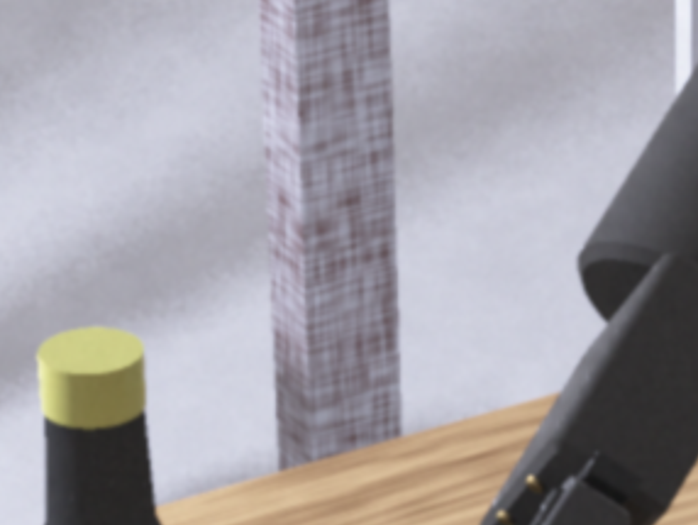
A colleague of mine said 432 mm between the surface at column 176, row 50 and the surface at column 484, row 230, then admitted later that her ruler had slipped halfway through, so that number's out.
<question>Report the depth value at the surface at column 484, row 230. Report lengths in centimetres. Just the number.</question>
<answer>399.2</answer>
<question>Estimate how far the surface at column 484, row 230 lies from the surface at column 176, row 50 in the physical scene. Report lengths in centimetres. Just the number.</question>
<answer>48.2</answer>
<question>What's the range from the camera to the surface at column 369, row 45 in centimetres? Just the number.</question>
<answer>327.8</answer>
